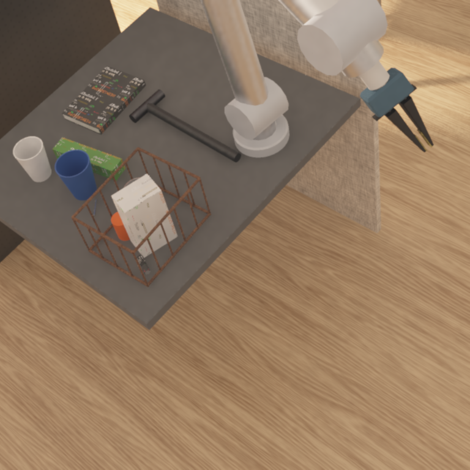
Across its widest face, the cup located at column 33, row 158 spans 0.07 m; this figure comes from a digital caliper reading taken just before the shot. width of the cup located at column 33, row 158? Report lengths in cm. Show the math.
Actual size = 7.0 cm (from the question)
No estimate is needed, so the answer is 7.0 cm.
